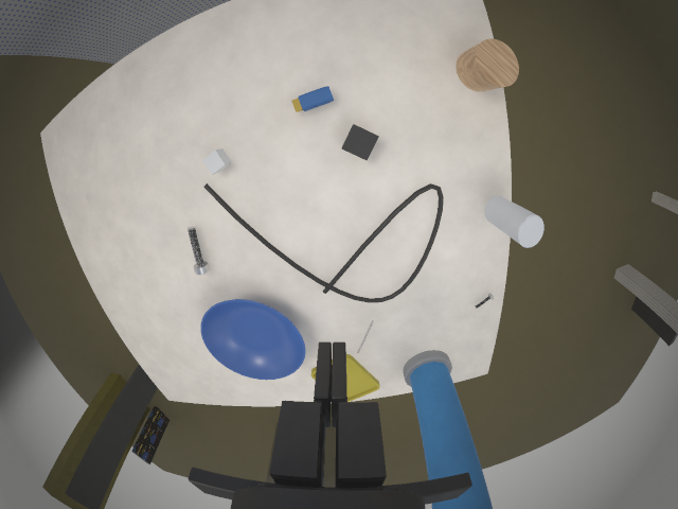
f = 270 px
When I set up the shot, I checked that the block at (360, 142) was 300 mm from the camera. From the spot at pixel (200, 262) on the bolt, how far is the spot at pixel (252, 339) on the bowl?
176 mm
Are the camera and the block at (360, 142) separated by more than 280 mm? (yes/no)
yes
